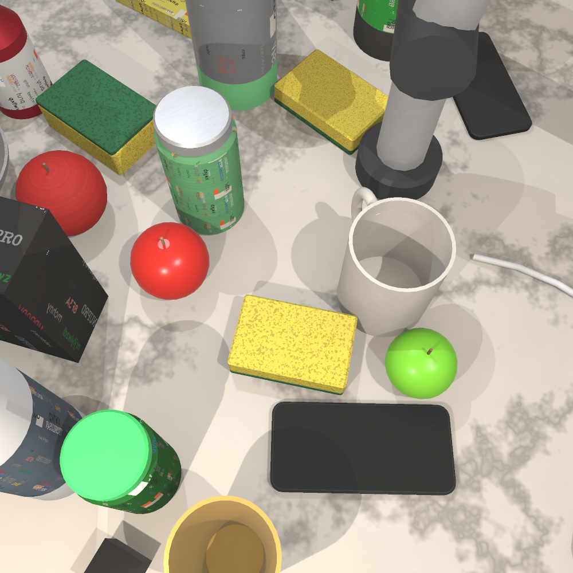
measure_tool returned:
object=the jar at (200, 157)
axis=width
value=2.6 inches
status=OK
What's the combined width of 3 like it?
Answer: 7.8 inches
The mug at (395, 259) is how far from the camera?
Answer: ~22.5 inches
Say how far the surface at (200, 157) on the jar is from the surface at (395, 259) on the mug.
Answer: ~8.5 inches
